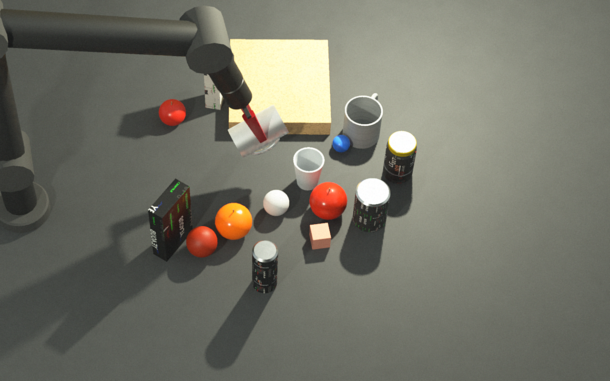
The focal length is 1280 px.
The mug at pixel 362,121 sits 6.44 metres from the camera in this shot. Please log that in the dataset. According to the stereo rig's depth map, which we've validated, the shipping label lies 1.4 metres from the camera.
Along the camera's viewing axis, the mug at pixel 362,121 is 6.44 metres out.
